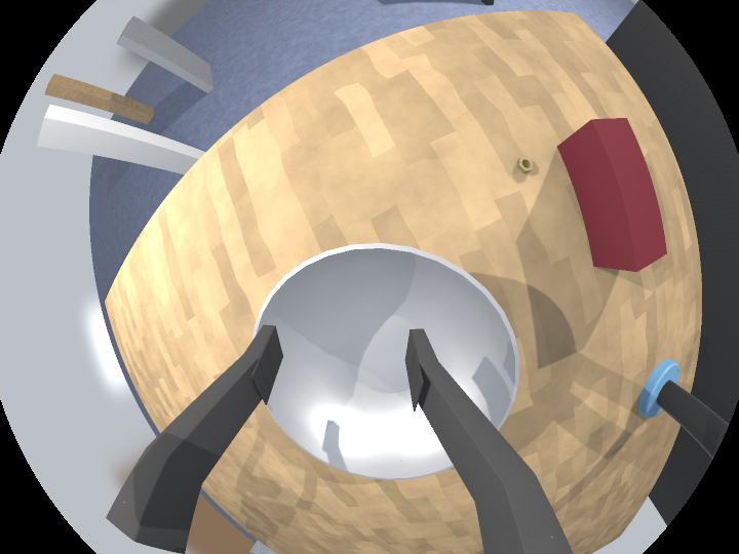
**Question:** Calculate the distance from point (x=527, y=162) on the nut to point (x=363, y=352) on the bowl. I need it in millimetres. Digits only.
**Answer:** 229

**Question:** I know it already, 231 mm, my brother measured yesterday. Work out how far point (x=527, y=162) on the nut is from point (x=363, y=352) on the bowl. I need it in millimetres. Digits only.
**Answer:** 231

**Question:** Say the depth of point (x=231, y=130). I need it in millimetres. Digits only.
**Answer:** 228

